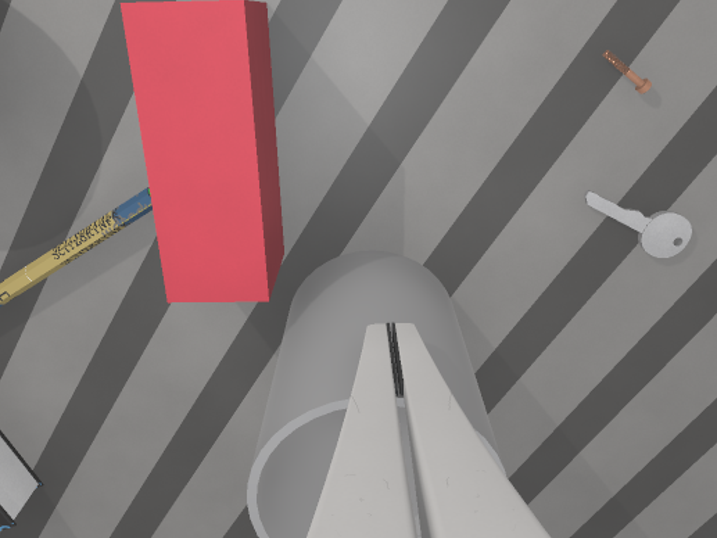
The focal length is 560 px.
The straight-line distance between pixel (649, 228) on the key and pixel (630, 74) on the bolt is 6.8 centimetres.
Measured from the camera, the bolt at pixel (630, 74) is 21.9 centimetres away.
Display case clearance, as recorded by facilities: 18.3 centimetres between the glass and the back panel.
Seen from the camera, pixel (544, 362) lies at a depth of 28 centimetres.
